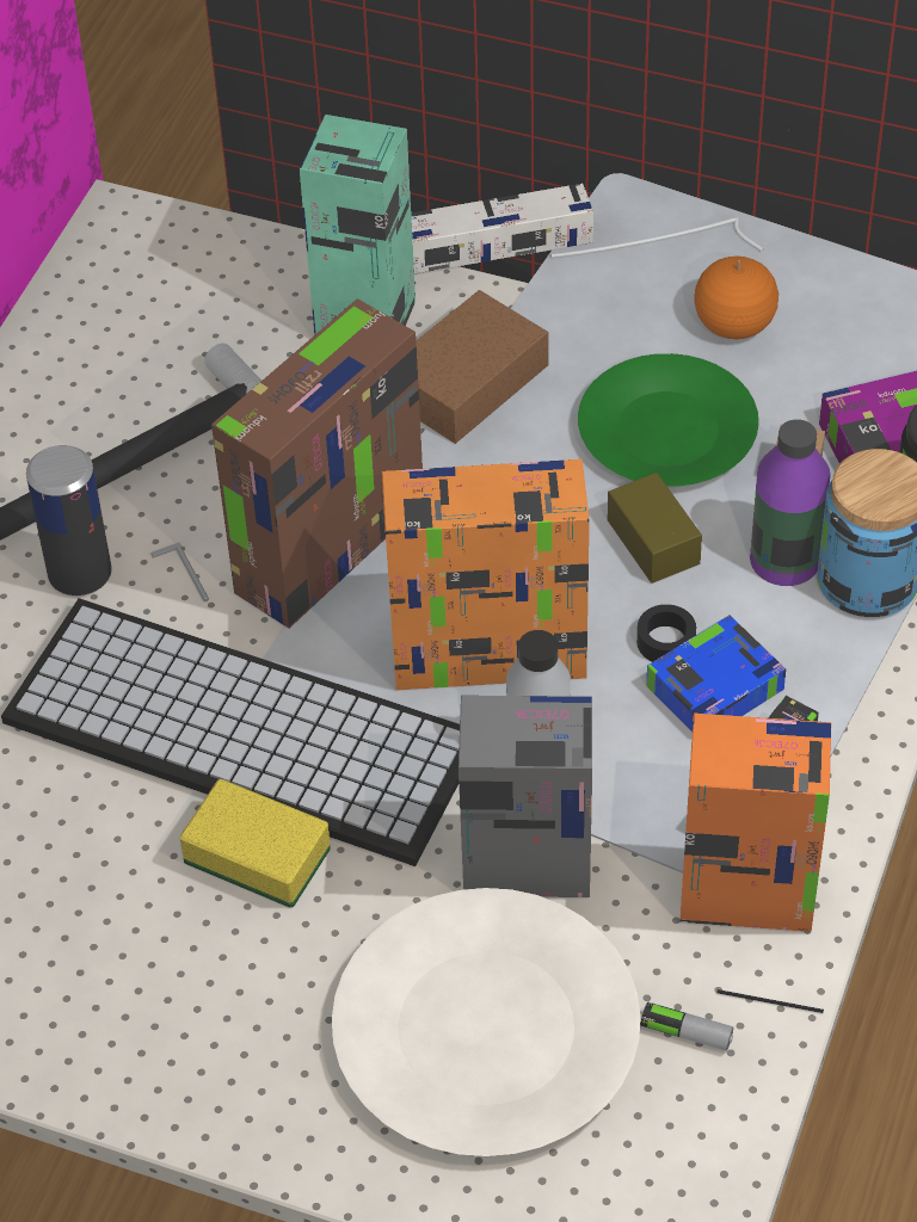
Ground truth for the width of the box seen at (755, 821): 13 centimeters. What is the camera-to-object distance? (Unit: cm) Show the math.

Actual size = 13.0 cm (as stated)
Edge pixels: (686, 818), (824, 827)
Size in pixels = √((824 - 686)² + (827 - 818)²) = 138 px
Focal length ≈ 2840 px
Distance = focal length · actual size / size in pixels = 2840 · 13.0 / 138 = 267.5 cm
